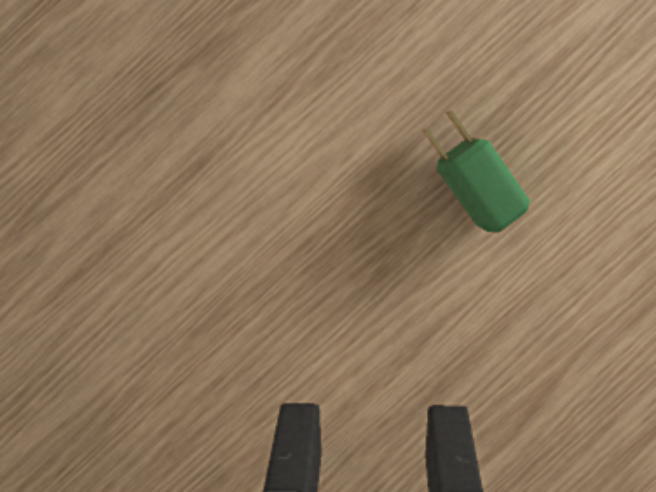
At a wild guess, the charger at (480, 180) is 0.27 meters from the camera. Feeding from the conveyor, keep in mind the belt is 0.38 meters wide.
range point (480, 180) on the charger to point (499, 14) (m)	0.077
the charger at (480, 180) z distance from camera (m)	0.226
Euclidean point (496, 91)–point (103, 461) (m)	0.247
